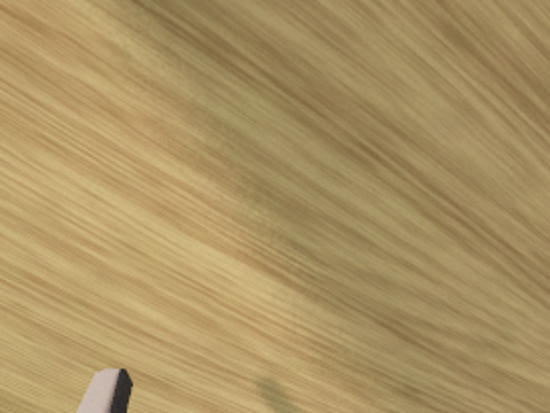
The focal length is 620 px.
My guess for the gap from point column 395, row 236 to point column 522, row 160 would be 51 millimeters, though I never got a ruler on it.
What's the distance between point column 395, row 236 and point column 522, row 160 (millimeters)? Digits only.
37
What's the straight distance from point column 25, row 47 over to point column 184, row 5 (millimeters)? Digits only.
37
